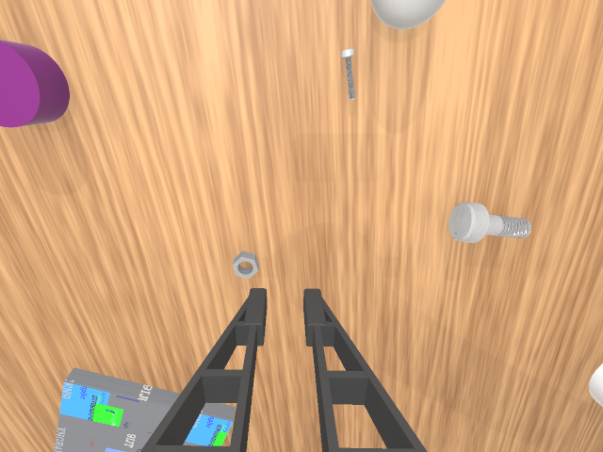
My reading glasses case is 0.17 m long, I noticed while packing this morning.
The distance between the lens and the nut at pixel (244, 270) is 0.261 m.
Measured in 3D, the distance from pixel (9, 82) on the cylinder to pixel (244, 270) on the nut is 0.196 m.
